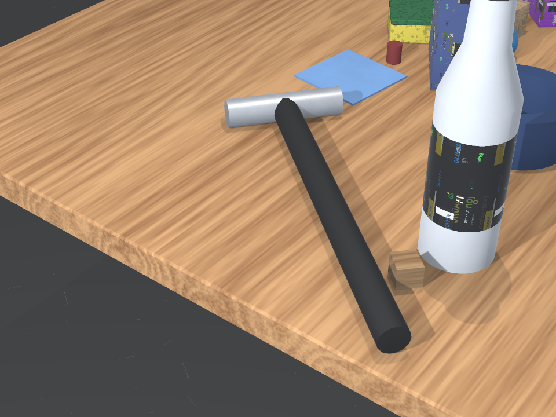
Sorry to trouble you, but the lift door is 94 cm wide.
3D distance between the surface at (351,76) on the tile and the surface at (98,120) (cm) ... 26
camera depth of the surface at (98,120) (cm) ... 87
